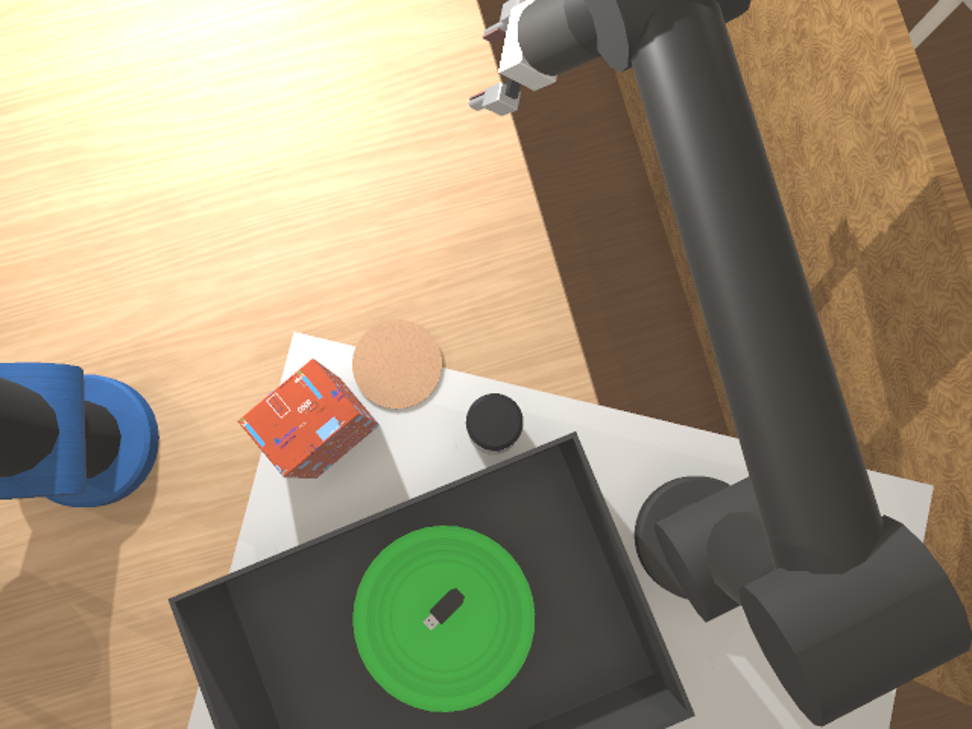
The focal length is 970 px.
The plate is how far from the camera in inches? 38.8 in
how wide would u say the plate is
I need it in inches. 7.1 in
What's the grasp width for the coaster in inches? 3.7 in
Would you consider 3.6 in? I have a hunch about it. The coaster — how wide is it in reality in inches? 3.7 in
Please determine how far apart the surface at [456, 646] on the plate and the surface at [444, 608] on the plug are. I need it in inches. 1.6 in
